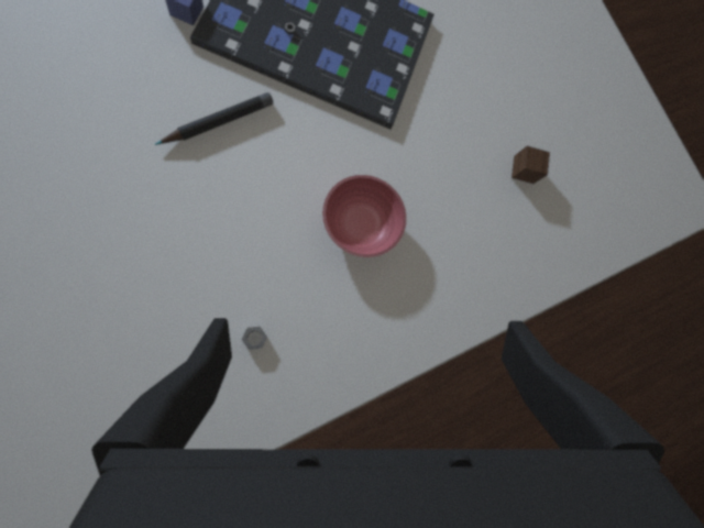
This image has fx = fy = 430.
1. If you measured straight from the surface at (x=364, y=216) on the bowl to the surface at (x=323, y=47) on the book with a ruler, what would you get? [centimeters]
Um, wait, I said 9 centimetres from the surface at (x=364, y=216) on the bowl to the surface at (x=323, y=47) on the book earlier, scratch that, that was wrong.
18.1 centimetres.
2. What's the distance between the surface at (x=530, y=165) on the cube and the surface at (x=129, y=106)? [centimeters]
39.5 centimetres.
